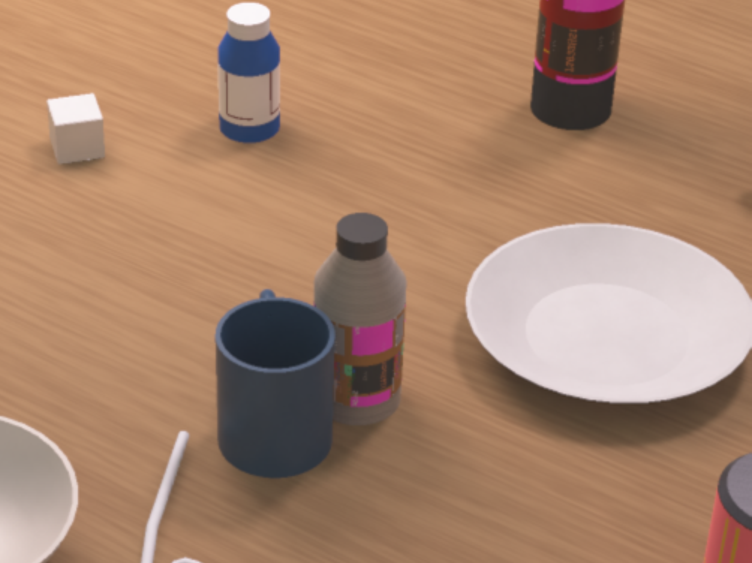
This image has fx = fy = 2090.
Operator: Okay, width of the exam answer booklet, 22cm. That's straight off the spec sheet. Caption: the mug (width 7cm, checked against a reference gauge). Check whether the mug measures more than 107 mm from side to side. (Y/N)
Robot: N
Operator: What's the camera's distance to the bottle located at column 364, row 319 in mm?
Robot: 1258 mm
